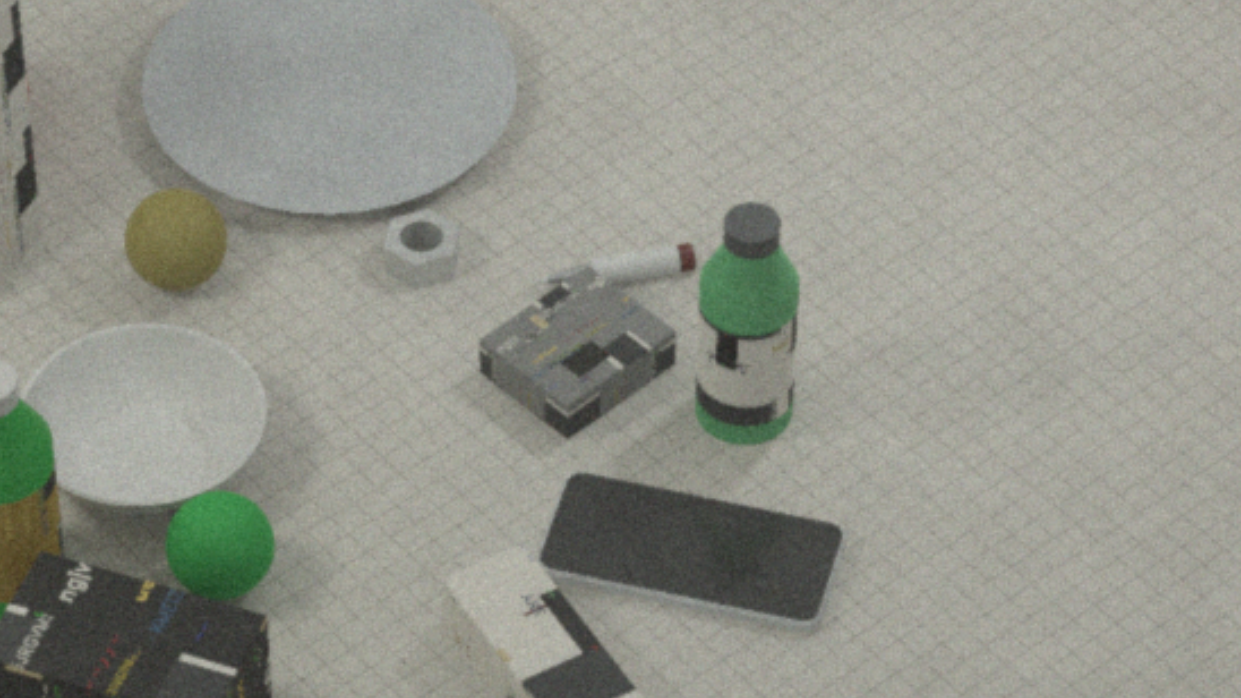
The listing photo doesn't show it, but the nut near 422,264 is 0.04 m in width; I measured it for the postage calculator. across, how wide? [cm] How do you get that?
True span ≈ 4.0 cm (given)
No estimate is needed, so the answer is 4.0 cm.
